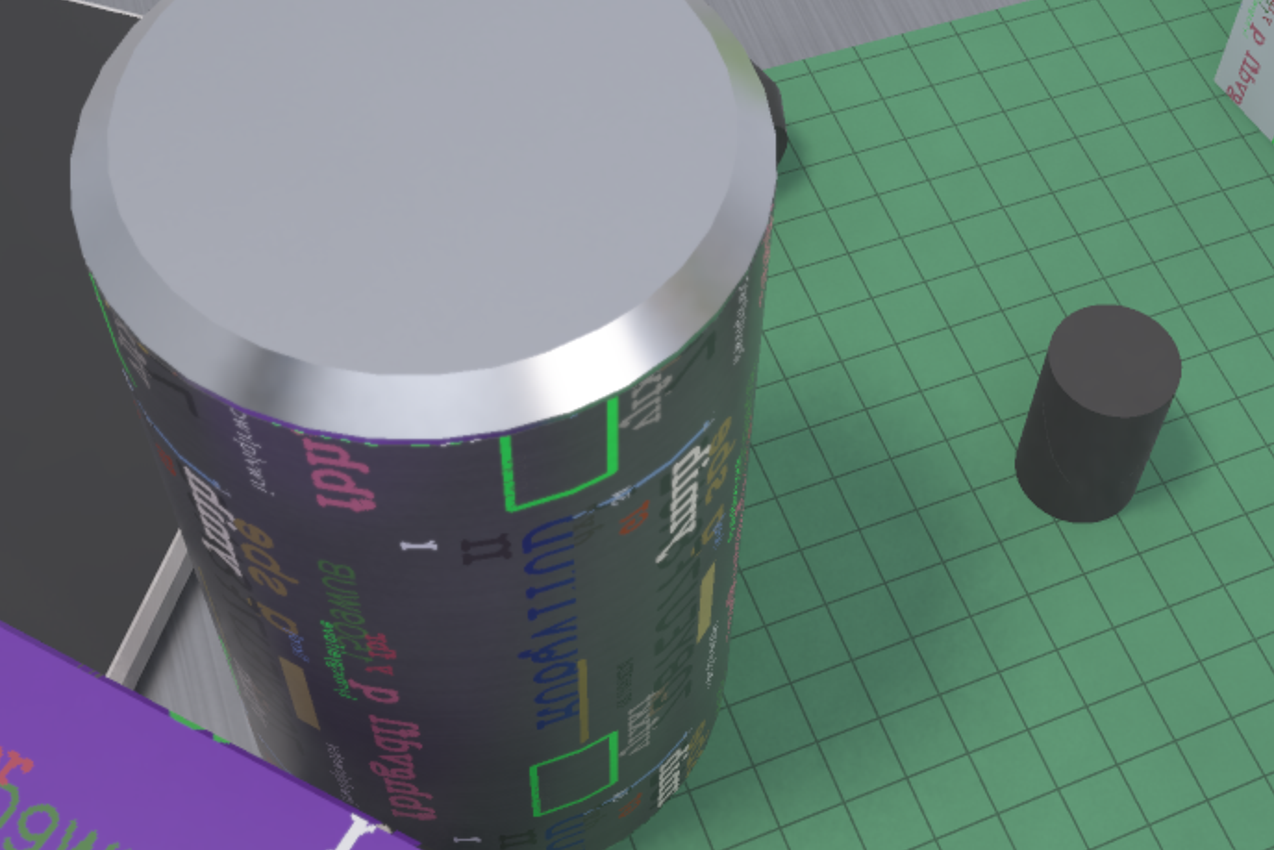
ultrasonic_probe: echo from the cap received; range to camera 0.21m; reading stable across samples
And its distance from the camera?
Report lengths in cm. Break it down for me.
Depth = 21.0 cm (your figure)
So the depth is 21.0 cm.
